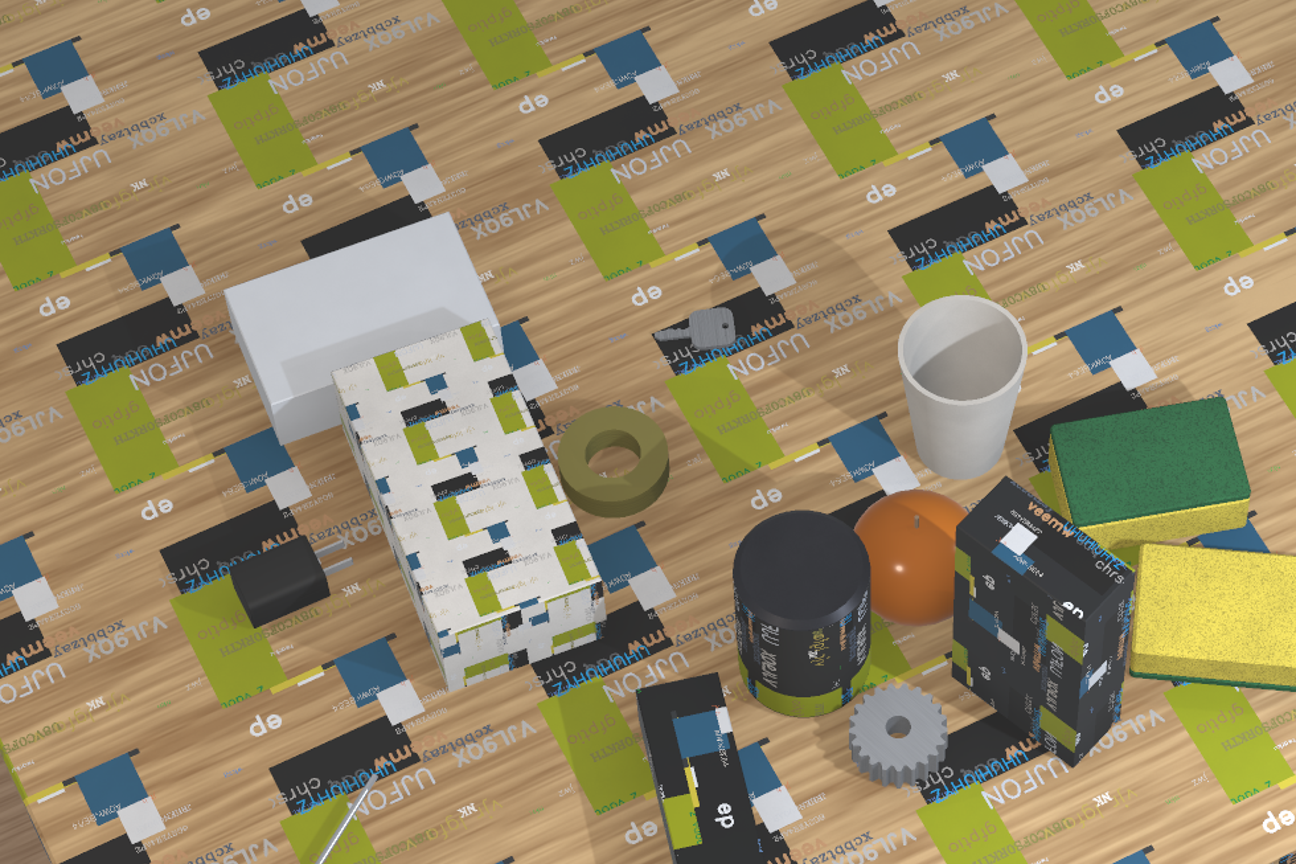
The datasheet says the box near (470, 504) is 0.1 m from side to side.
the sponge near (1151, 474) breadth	0.08 m
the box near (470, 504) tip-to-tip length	0.2 m
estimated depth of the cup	2.45 m
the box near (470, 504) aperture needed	0.1 m
